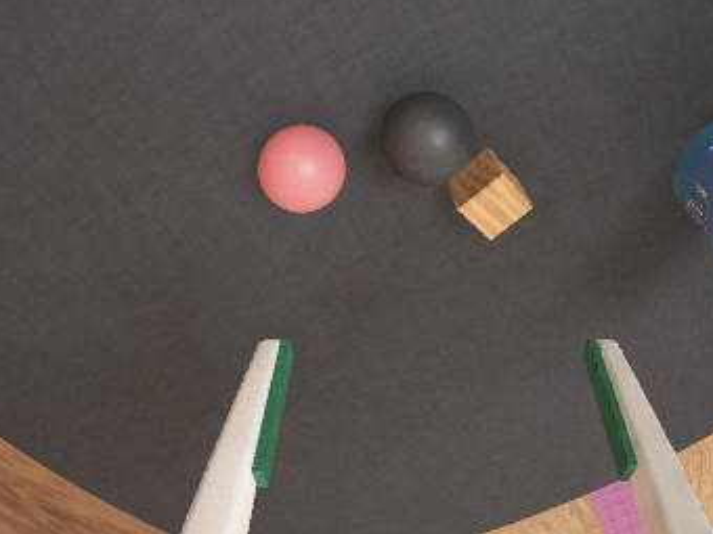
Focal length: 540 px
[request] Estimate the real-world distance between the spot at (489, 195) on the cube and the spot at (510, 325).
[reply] 13.4 cm
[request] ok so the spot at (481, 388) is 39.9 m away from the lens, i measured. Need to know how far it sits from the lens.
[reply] Roughly 39.9 cm. The 39.9 m figure must have the wrong number or unit.
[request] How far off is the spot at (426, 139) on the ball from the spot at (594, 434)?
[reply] 39.4 cm
